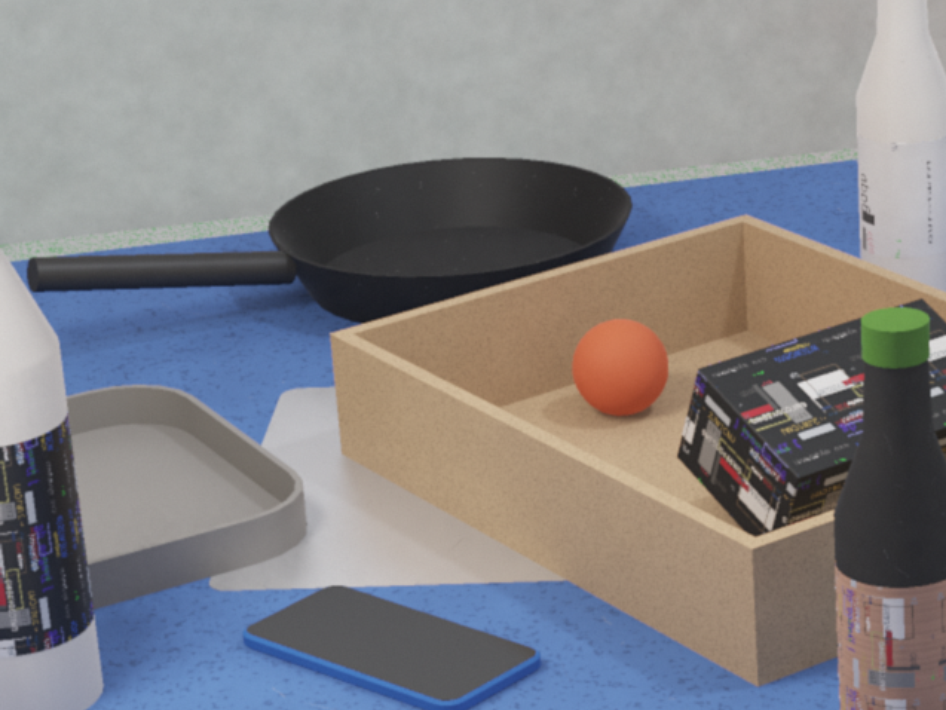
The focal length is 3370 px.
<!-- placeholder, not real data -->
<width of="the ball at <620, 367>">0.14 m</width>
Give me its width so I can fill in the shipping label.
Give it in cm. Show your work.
Distance from the camera ≈ 197.1 cm
Opposite edges: (572, 367), (667, 367)
Apparent size = 667 − 572 = 95 px
Physical size = distance from the camera × apparent size ÷ focal length = 197.1 × 95 ÷ 3370 = 5.6 cm
